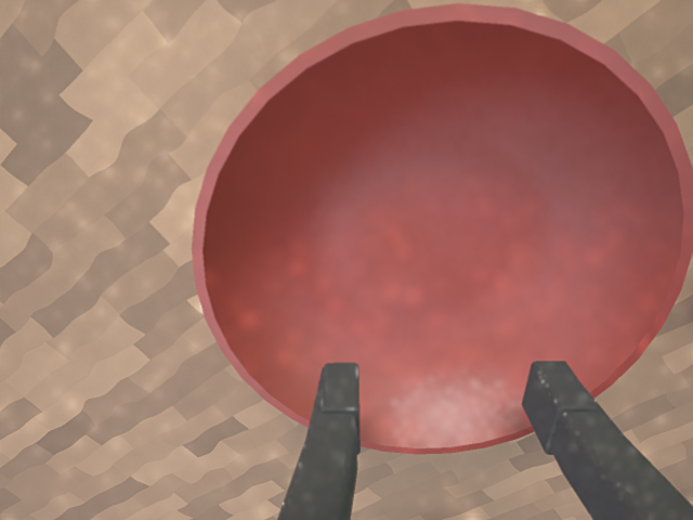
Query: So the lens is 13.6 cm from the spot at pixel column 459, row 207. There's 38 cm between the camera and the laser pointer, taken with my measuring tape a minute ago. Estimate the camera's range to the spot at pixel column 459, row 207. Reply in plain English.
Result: The spot at pixel column 459, row 207 has a depth from the camera of 13.6 cm.
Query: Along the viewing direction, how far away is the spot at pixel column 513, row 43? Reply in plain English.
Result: The range from the camera to the spot at pixel column 513, row 43 is 9.4 cm.
